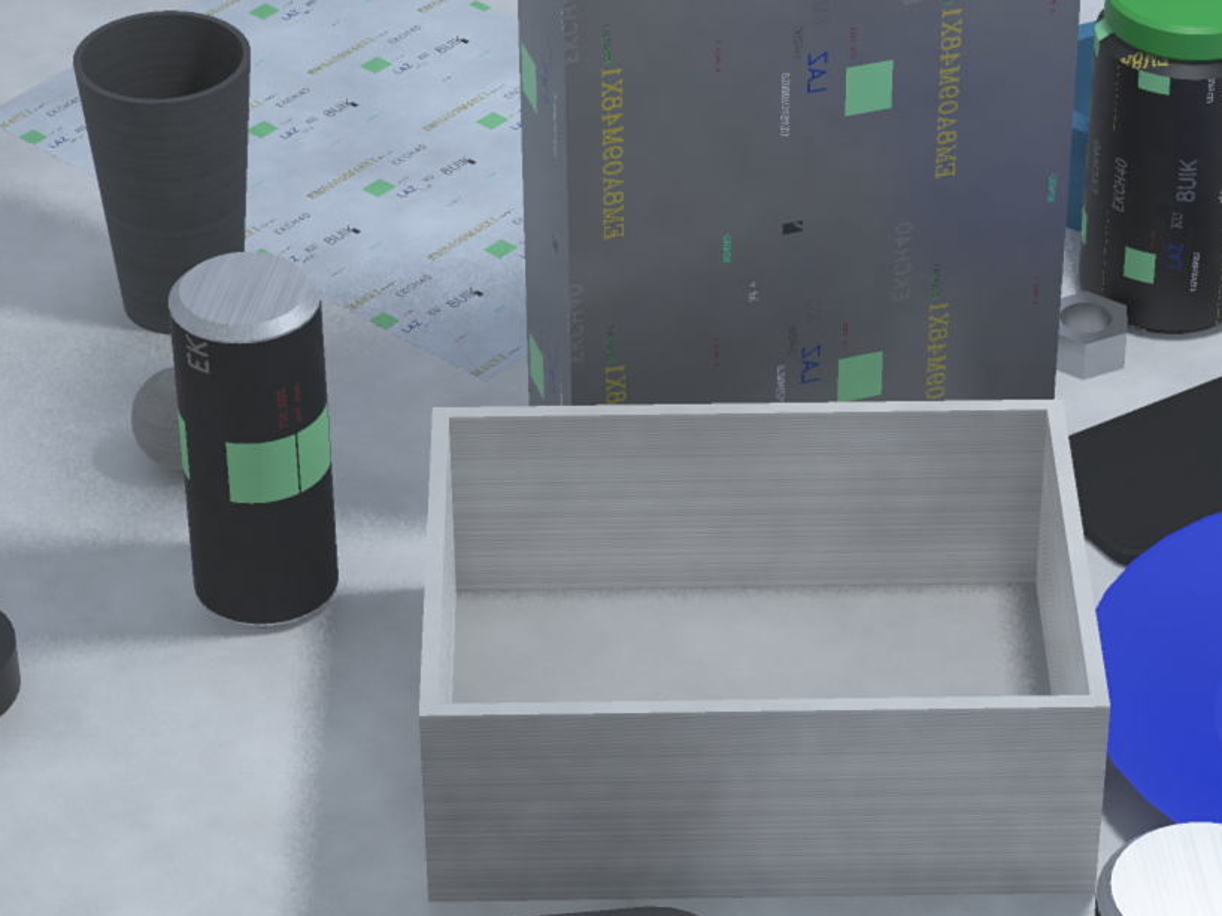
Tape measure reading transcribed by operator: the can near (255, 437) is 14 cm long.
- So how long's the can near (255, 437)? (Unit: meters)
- 0.14 m
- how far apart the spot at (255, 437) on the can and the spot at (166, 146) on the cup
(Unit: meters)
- about 0.19 m
